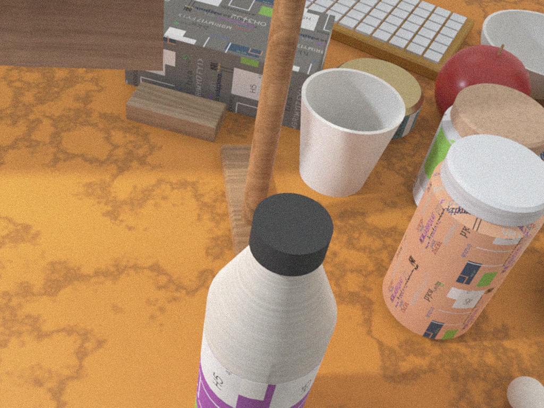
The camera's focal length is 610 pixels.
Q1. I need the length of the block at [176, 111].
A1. 8 centimeters

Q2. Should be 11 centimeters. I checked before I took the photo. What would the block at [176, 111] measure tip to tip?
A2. 11 centimeters

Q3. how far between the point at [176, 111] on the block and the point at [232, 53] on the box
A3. 9 centimeters

